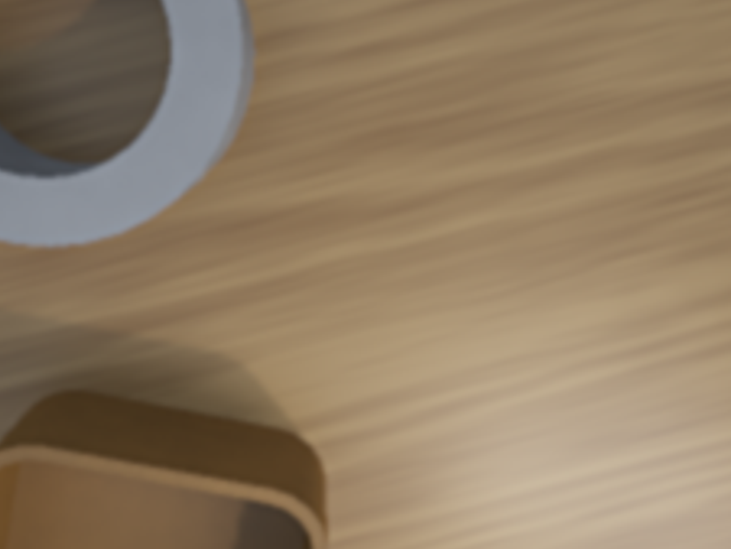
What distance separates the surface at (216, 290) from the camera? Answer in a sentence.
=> It's 308 mm away.
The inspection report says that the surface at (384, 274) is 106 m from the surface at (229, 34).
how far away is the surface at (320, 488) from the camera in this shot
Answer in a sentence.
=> The surface at (320, 488) sits about 298 mm away.
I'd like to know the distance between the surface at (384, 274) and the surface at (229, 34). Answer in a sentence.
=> That 106 m doesn't fit this picture. I'd estimate 106 mm.
